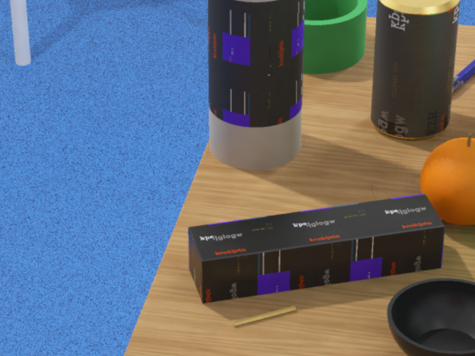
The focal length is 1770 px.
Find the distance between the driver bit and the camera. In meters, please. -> 1.28 metres.
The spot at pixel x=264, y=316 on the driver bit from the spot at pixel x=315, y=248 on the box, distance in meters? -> 0.06 metres.
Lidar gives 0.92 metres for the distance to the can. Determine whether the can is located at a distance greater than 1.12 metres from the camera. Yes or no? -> No.
